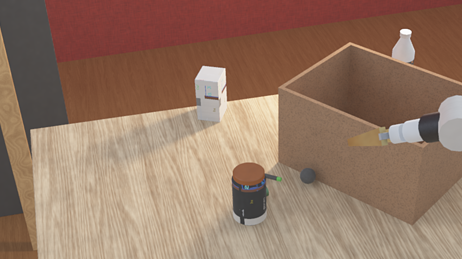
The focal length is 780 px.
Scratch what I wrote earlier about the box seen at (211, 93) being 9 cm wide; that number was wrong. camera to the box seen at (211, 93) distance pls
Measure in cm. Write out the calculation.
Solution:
Real size ≈ 8.3 cm
Edges: (196, 94), (226, 93)
Size in pixels = √((226 − 196)² + (94 − 93)²) = 30 px
Depth = focal length × real size / size in pixels = 780 × 8.3 / 30 = 215.8 cm
